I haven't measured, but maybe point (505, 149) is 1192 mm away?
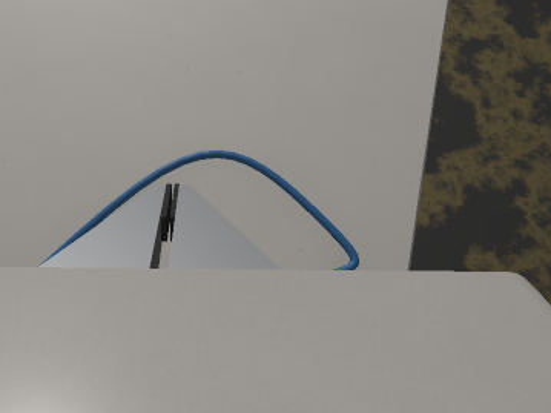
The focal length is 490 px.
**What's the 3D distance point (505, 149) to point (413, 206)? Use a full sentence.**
The Euclidean distance from point (505, 149) to point (413, 206) measures 1071 mm.

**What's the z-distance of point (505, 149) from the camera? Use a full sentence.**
In camera coordinates, point (505, 149) has a depth of 1358 mm.

